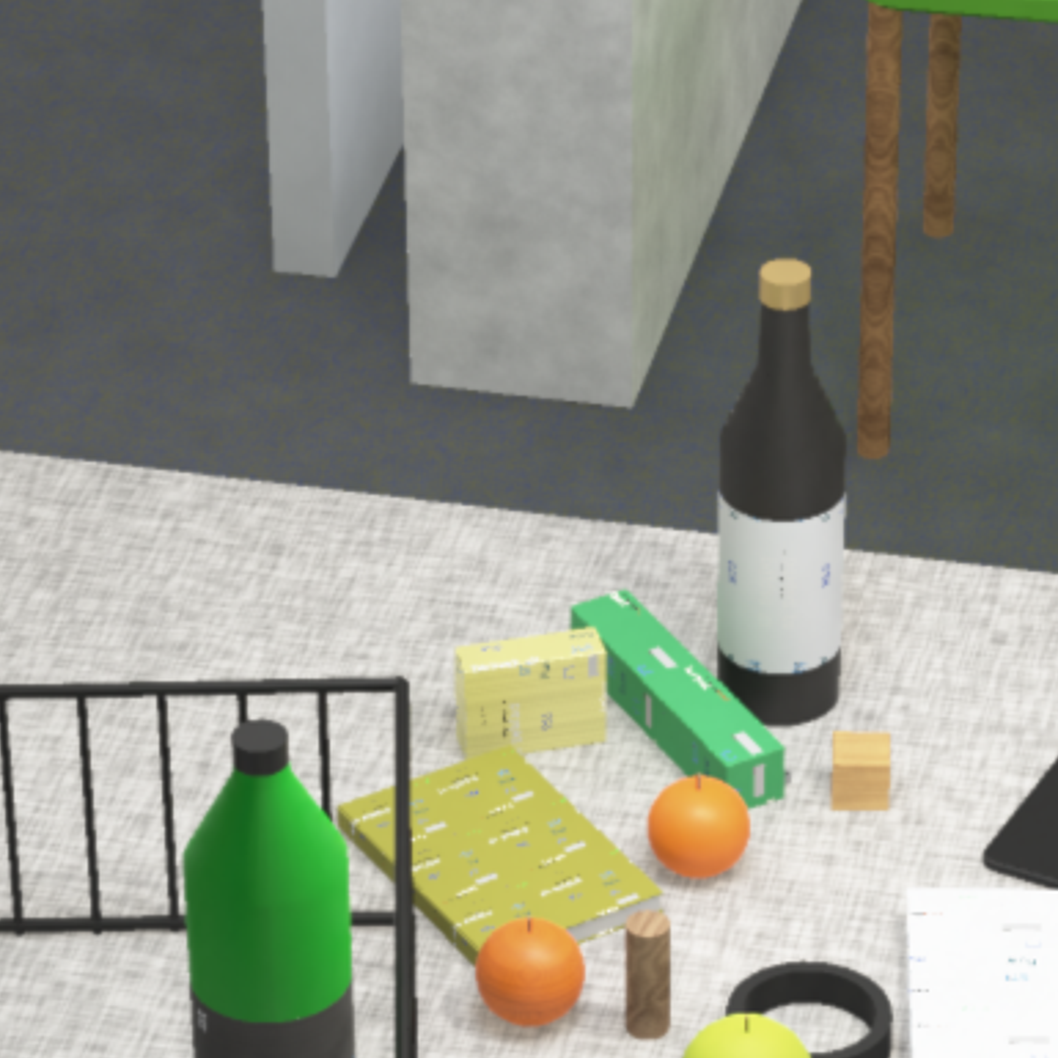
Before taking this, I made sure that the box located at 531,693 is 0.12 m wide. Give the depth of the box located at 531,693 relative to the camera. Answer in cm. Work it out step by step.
Physical size ≈ 12.0 cm, as given
Edge pixels: (458, 705), (605, 684)
Apparent size = √((605 − 458)² + (705 − 684)²) = 148 px
Focal length ≈ 5750 px
Distance = focal length × physical size / apparent size = 5750 × 12.0 / 148 = 466.2 cm
